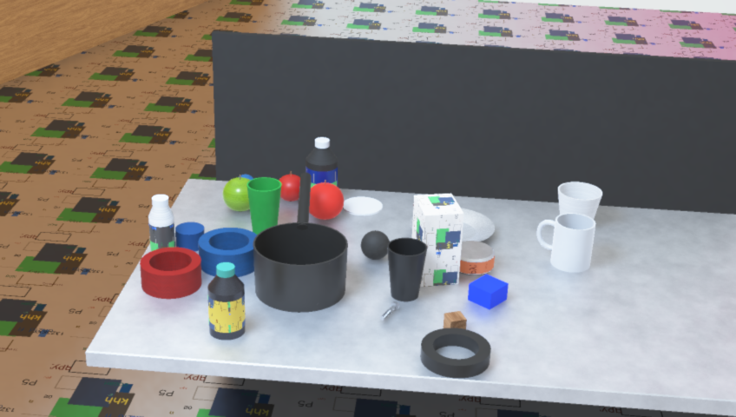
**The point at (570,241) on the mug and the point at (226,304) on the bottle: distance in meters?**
About 0.68 metres.

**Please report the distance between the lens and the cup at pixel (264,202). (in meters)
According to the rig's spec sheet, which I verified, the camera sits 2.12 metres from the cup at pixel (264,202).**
2.12 metres.

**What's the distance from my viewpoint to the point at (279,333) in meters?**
About 1.84 metres.

